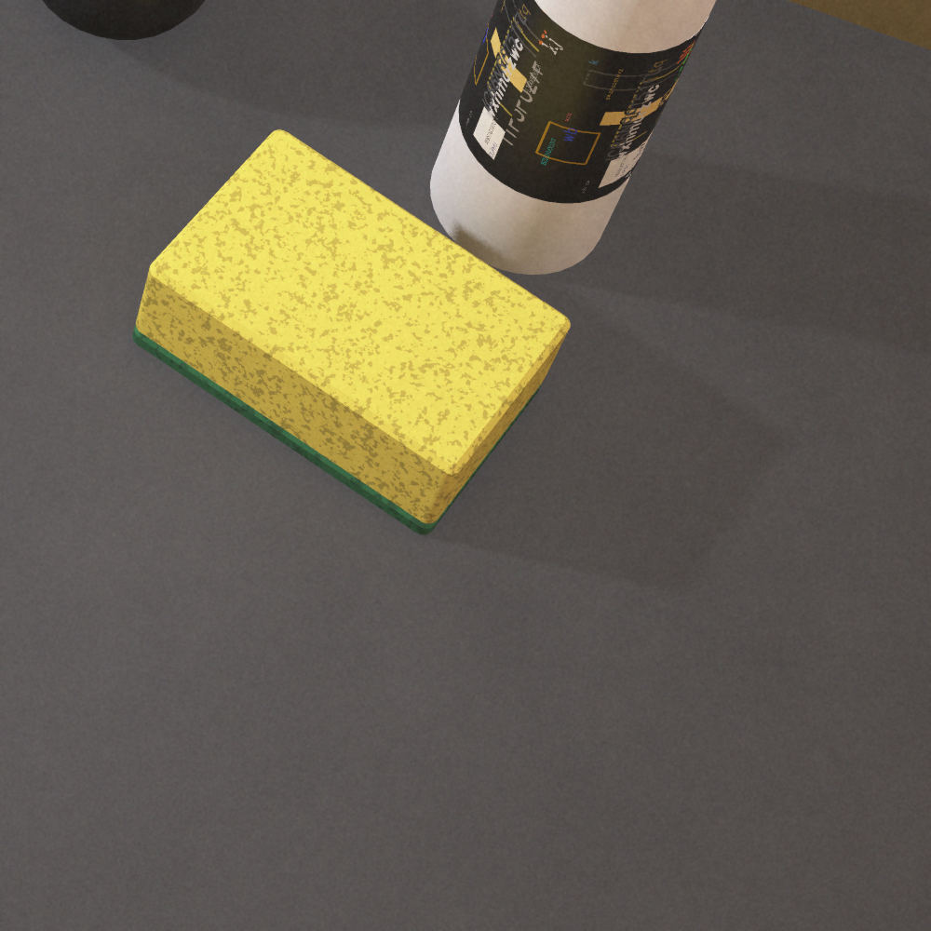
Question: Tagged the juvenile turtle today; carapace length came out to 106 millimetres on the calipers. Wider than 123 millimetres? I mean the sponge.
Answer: No.

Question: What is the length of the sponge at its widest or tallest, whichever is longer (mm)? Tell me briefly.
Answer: Roughly 115 millimetres.

